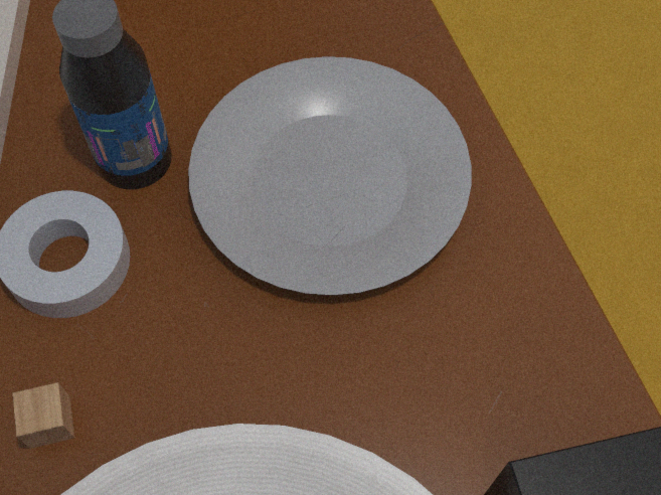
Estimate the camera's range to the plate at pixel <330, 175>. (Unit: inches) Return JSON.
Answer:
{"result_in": 19.5}
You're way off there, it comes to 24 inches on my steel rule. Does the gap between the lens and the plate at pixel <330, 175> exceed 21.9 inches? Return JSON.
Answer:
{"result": true}
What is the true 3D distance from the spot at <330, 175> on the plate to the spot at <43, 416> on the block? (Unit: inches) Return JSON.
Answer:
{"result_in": 9.8}
